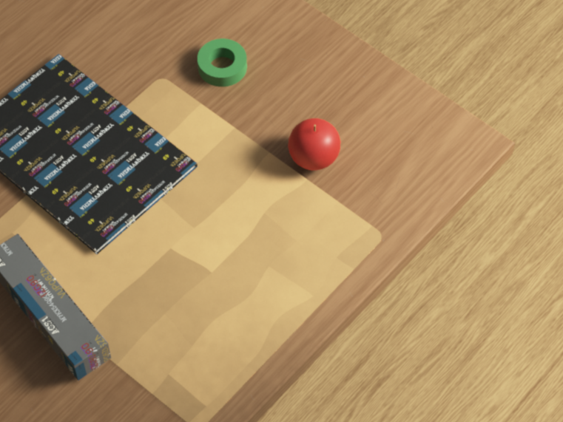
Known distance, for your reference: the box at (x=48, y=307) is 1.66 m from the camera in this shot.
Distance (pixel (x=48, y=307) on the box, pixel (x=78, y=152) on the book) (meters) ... 0.23
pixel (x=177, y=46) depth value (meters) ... 1.9
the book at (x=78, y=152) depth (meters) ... 1.8
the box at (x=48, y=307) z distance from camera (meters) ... 1.66
